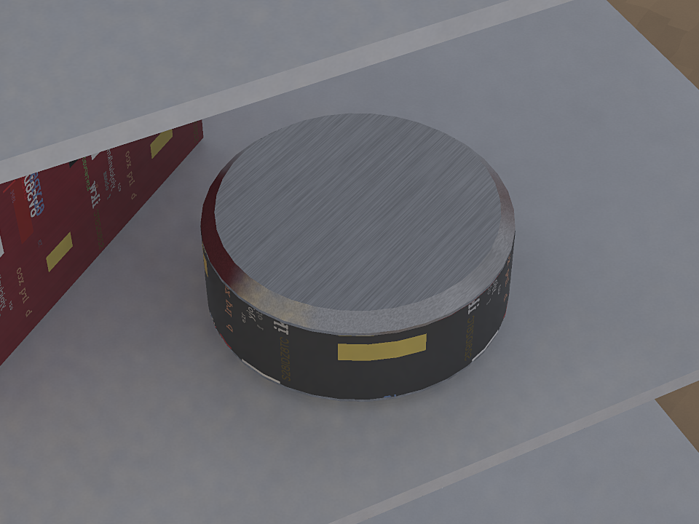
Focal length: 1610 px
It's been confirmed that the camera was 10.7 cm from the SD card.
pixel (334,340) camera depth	40.9 cm
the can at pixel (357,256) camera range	42 cm
